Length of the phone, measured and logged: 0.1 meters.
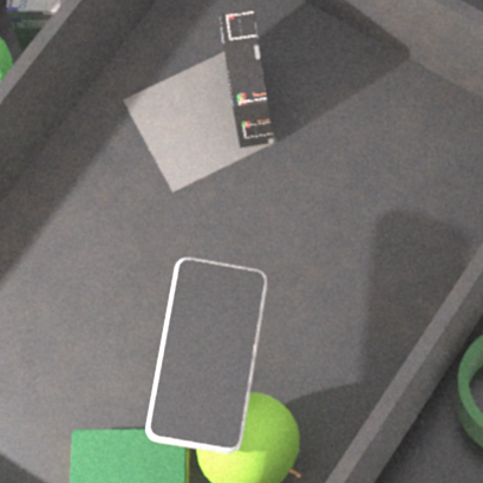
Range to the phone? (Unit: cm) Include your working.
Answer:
Actual size = 10.0 cm, as given
Edge pixels: (191, 446), (224, 264)
Size in pixels = √((224 − 191)² + (446 − 264)²) = 185 px
Focal length ≈ 1780 px
Depth = focal length × actual size ÷ size in pixels = 1780 × 10.0 ÷ 185 = 96.2 cm
